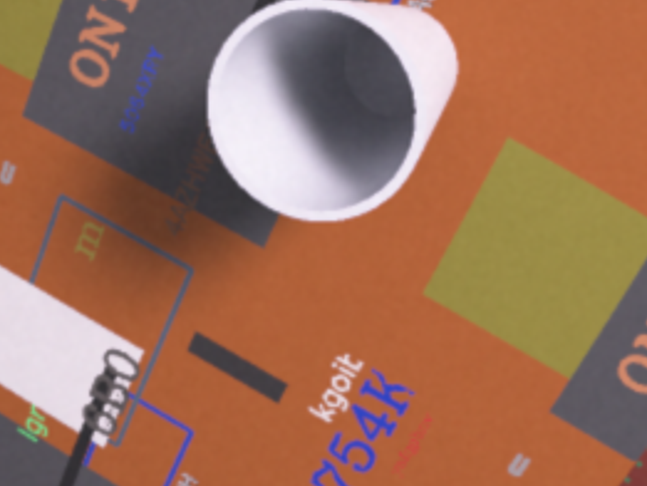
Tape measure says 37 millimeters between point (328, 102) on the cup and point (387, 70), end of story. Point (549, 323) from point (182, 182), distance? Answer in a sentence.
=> The straight-line distance between point (549, 323) and point (182, 182) is 193 millimeters.
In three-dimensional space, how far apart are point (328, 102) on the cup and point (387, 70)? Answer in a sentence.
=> The direct distance between point (328, 102) on the cup and point (387, 70) works out to 37 millimeters.
